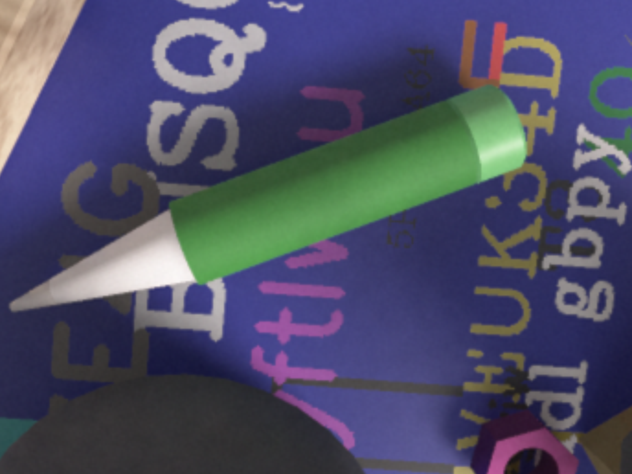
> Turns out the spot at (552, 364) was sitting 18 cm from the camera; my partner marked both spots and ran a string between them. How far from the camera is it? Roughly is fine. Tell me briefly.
18 cm, as you mentioned.
